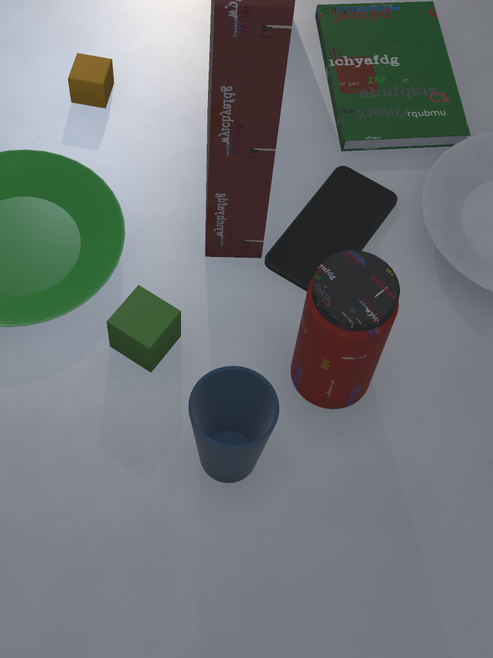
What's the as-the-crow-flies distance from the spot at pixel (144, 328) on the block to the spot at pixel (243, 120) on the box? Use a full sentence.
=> Going straight from the spot at pixel (144, 328) on the block to the spot at pixel (243, 120) on the box covers 19.4 cm.
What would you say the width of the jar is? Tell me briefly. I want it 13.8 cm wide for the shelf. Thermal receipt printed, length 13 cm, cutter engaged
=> The width across the jar works out to 6.8 cm.
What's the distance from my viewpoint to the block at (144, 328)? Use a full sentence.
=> In camera coordinates, the block at (144, 328) has a depth of 80.7 cm.
